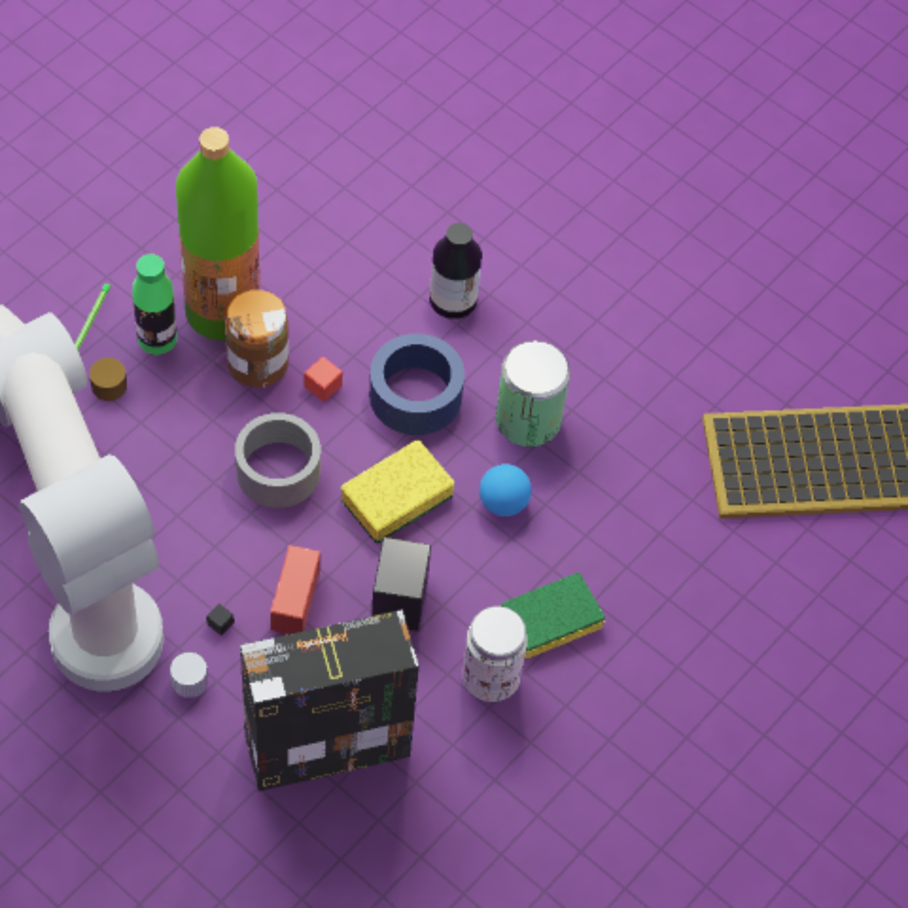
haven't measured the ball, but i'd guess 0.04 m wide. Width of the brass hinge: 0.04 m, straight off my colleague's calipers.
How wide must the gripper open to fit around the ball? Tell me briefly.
Close to 0.06 m.

